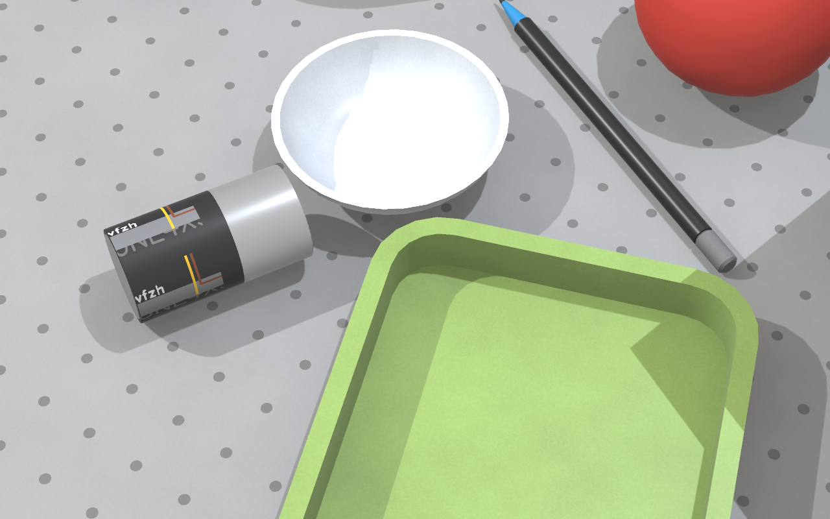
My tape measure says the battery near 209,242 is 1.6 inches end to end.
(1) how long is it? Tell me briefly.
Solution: The overall length of the battery near 209,242 works out to 1.6 inches.
